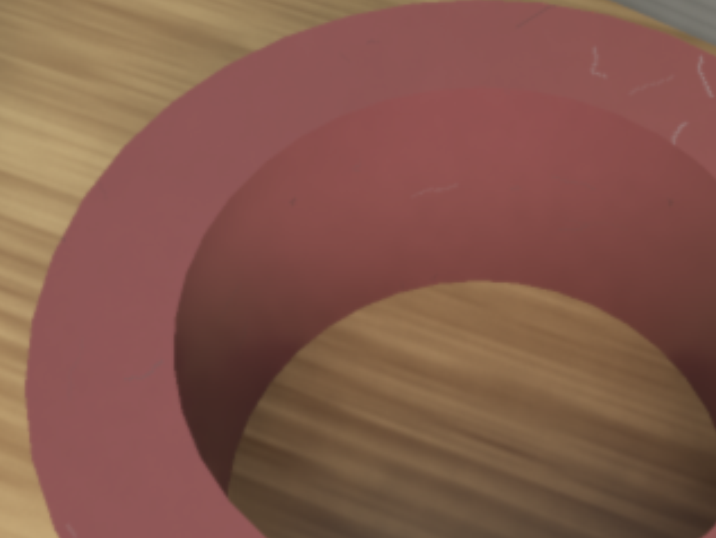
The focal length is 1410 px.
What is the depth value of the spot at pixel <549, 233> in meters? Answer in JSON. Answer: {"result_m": 0.22}
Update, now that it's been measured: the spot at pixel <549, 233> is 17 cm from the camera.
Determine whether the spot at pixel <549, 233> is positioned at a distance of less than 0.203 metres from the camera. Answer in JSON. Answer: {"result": true}
